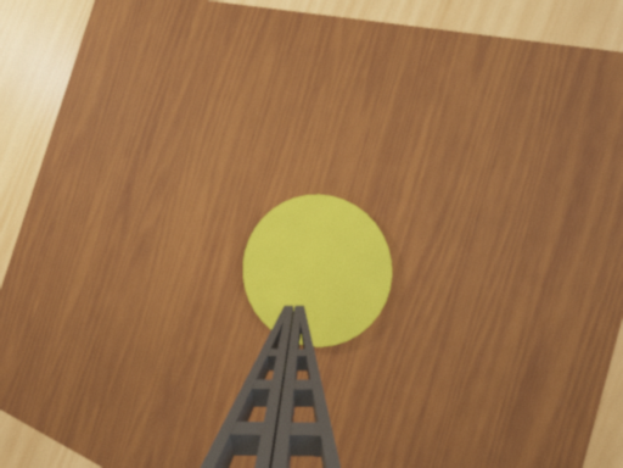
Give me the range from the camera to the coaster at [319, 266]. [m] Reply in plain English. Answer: The camera is 0.159 meters from the coaster at [319, 266].
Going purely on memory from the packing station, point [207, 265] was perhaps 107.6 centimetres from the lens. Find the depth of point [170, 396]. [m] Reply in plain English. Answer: The depth is 0.173 meters.
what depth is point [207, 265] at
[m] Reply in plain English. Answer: About 0.176 meters.
